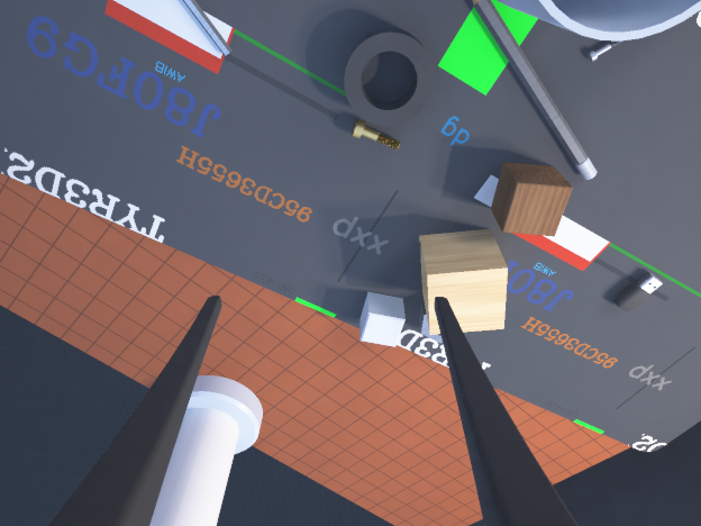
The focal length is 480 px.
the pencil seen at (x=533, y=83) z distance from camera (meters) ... 0.281
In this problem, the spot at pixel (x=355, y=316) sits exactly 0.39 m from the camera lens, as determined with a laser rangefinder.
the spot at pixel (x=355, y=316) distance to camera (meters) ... 0.39
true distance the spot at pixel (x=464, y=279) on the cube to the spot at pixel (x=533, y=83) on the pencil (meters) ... 0.123
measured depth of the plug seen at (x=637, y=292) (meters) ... 0.357
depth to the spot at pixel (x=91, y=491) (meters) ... 0.095
